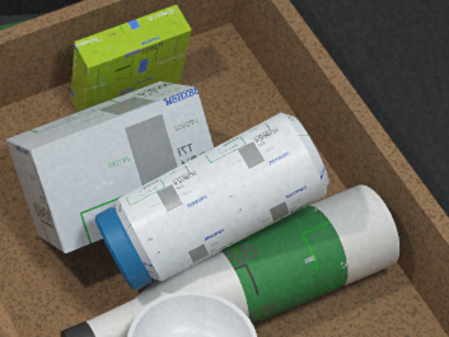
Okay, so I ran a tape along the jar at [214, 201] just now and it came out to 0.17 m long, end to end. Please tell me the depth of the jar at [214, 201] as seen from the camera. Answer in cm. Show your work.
Actual span: about 17.0 cm (given)
Edges: (111, 254), (314, 148)
Apparent span = sqrt((314 - 111)^2 + (254 - 148)^2) = 229 px
Focal length: about 1250 px
Depth = focal length * actual span / apparent span = 1250 * 17.0 / 229 = 92.8 cm
